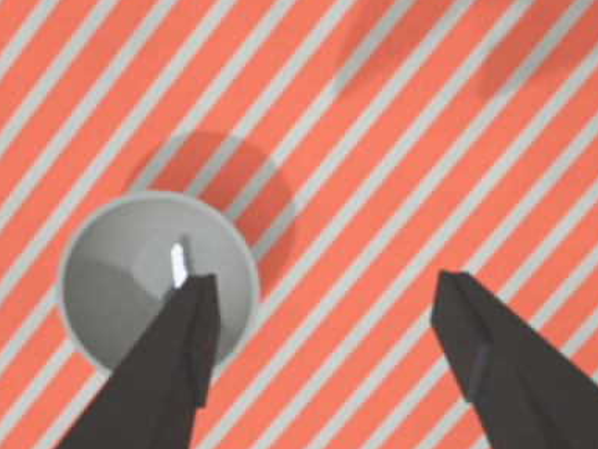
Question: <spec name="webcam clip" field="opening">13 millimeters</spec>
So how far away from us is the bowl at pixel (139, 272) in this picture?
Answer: 201 millimeters

